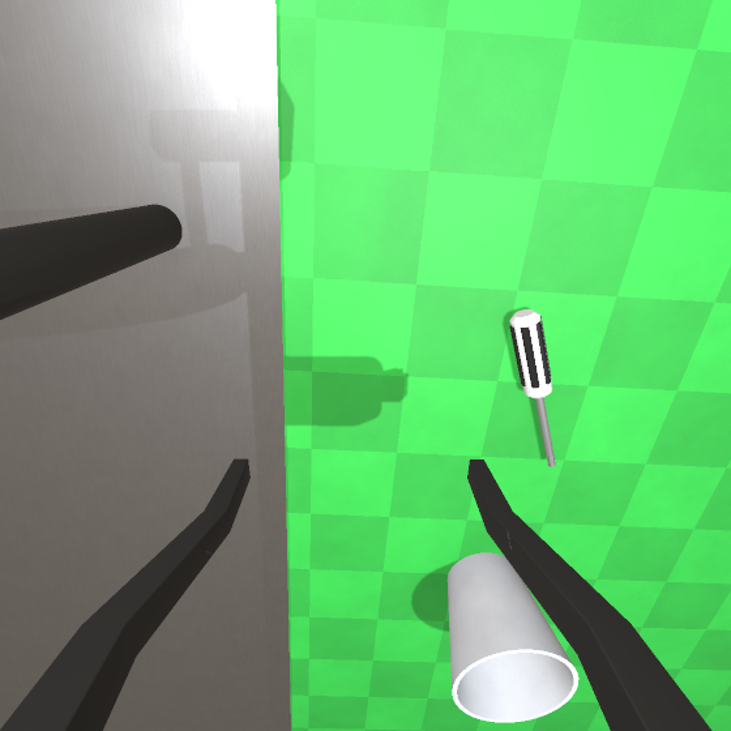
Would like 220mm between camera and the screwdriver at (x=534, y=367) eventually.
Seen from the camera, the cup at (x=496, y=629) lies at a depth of 263mm.
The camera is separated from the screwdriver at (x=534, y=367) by 239mm.
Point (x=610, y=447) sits 284mm from the camera.
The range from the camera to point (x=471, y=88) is 197mm.
